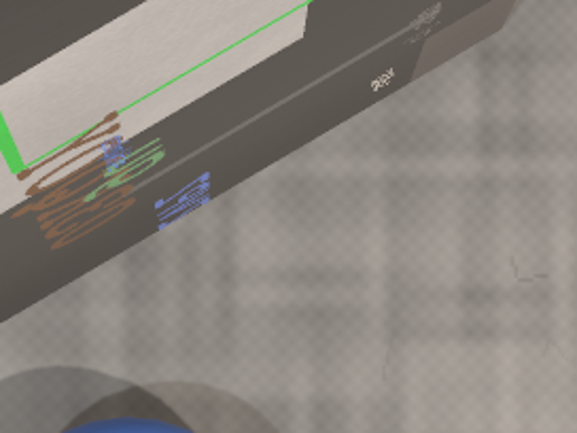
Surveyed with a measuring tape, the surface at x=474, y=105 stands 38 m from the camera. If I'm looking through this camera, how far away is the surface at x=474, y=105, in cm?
About 37.6cm, going by the photo. Is 38 m a typo?
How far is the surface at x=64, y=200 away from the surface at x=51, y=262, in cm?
3.9cm
